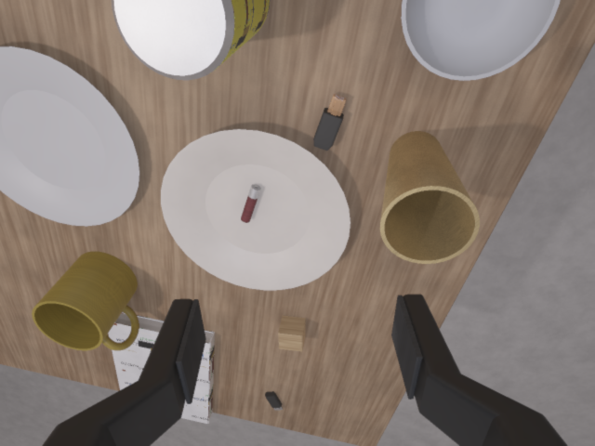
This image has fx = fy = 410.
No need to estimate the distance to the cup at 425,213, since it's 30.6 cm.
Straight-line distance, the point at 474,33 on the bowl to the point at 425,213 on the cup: 12.6 cm.
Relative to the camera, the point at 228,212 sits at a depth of 39.5 cm.
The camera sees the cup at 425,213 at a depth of 30.6 cm.
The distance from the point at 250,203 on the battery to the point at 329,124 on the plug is 10.4 cm.
